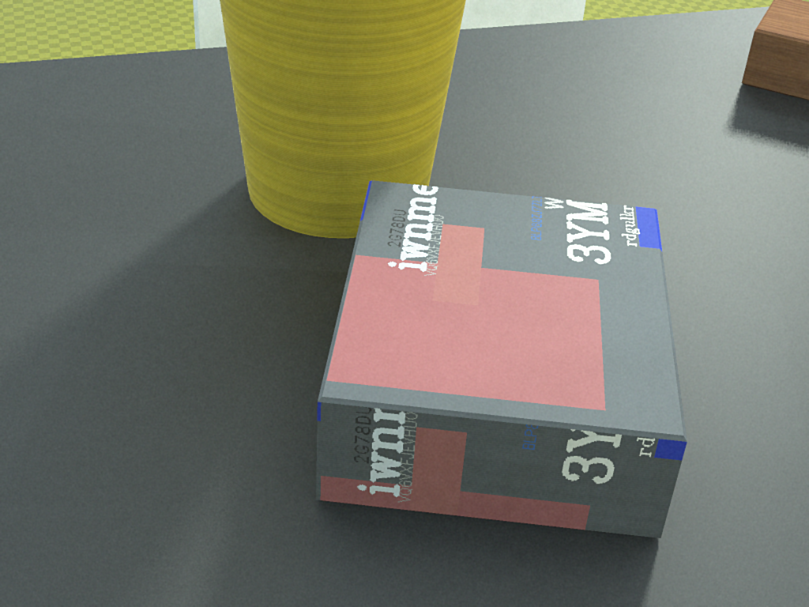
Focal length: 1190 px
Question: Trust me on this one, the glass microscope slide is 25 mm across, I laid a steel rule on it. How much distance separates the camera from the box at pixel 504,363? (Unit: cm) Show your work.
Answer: Real span ~ 7.2 cm
Opposite edges: (332, 337), (678, 375)
Apparent span = sqrt((678 - 332)**2 + (375 - 337)**2) = 348 px
Depth = focal length * real span / apparent span = 1190 * 7.2 / 348 = 24.6 cm
